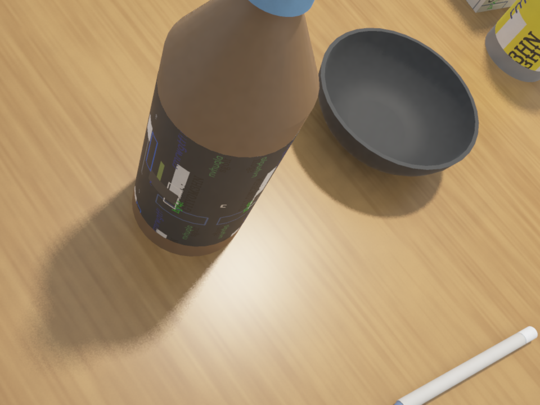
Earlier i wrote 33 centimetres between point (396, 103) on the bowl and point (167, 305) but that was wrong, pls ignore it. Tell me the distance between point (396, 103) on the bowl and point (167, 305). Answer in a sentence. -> From point (396, 103) on the bowl to point (167, 305) it is 24.5 centimetres.
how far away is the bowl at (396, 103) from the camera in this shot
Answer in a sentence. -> The distance from the camera to the bowl at (396, 103) is 44.4 centimetres.
